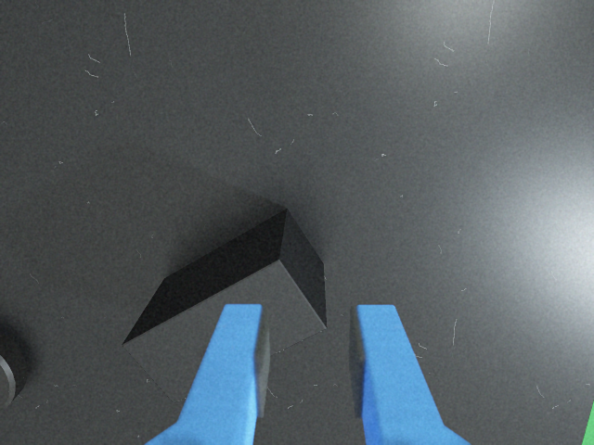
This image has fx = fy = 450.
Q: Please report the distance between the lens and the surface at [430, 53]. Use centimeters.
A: About 28.3 cm from the camera.
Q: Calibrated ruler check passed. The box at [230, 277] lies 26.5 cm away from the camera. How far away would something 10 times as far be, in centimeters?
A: That comes to 265 cm.
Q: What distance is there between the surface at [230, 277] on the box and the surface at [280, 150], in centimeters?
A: It comes to 9.8 cm.
